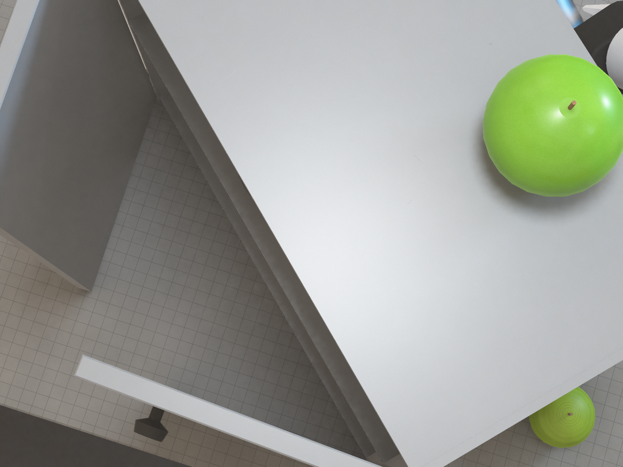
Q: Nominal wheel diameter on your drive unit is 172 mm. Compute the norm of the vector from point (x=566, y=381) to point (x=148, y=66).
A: Around 554 mm.
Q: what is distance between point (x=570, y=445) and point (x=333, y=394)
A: Around 232 mm.
